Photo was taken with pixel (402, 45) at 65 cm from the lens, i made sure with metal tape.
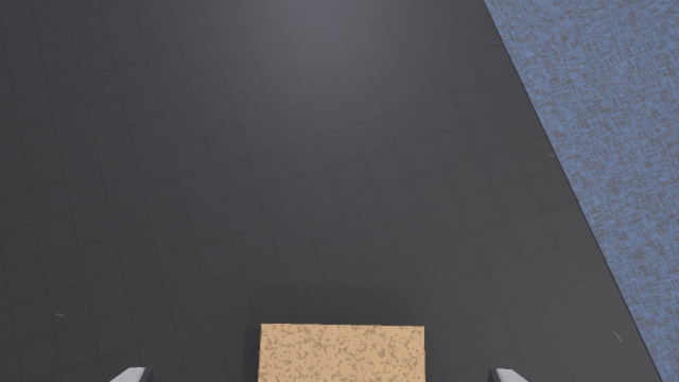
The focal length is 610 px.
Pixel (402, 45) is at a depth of 65 cm.
